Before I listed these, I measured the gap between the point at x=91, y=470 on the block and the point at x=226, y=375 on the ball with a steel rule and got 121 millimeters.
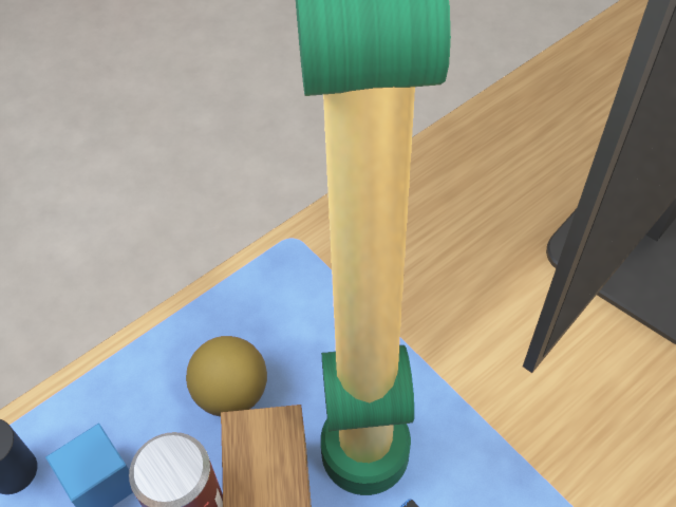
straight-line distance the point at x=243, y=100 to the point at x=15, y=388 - 785 millimeters
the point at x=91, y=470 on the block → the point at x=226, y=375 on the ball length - 121 millimeters
